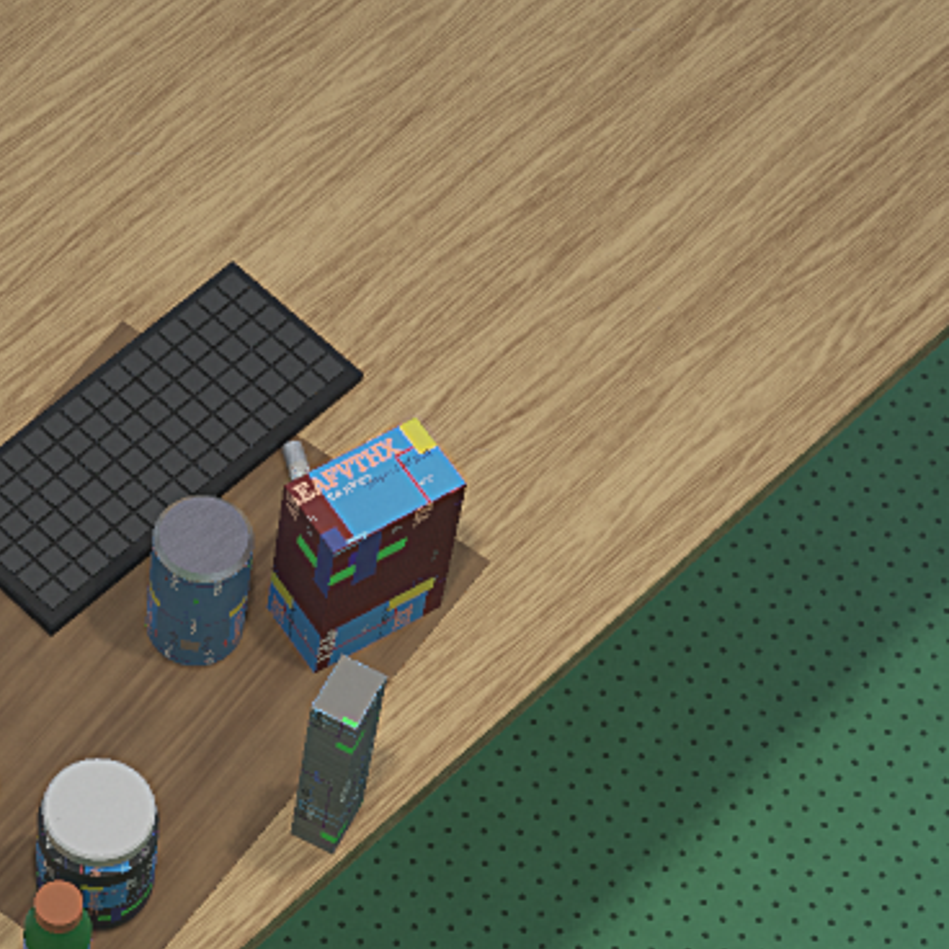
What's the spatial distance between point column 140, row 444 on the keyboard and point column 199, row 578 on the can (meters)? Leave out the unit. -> 0.2
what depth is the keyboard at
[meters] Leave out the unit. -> 2.72
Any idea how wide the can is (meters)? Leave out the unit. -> 0.06
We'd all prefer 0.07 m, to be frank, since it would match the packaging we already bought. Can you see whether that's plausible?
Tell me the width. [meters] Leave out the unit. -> 0.06
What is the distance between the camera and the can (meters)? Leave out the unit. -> 2.55
